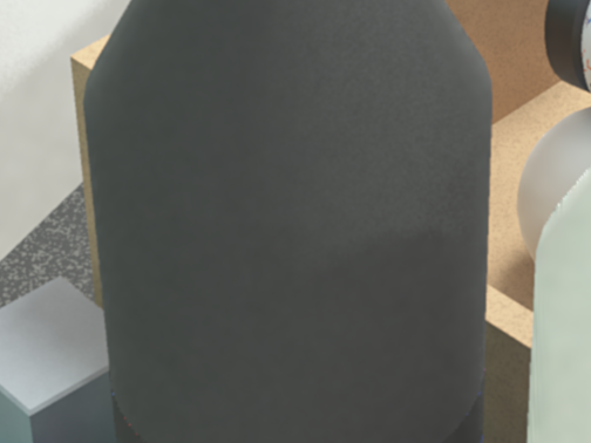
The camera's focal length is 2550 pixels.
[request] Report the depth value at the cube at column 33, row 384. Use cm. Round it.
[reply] 75 cm
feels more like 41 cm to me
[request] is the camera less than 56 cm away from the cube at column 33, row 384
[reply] no
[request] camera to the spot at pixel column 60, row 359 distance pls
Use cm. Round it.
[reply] 76 cm
